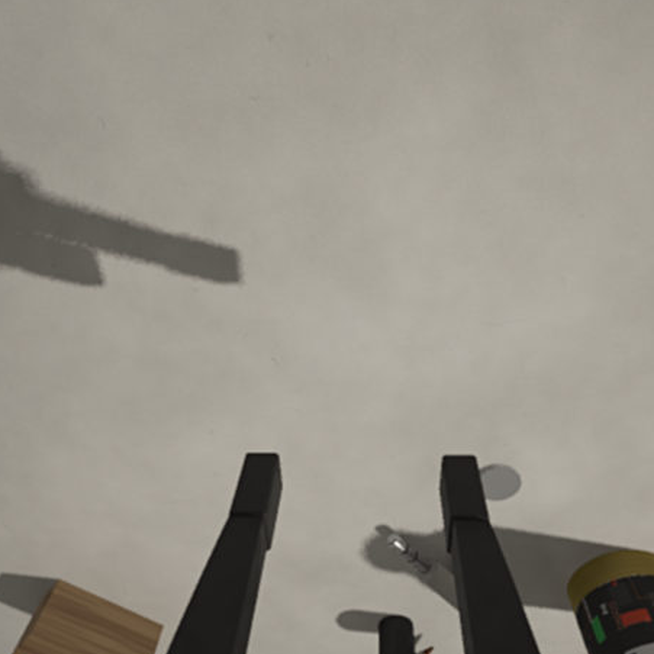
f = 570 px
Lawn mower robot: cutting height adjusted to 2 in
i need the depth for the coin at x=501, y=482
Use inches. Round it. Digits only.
10
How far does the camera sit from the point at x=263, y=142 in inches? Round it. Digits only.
8
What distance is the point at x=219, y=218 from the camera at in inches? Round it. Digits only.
8
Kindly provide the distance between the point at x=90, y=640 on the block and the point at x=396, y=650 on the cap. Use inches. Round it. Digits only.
6
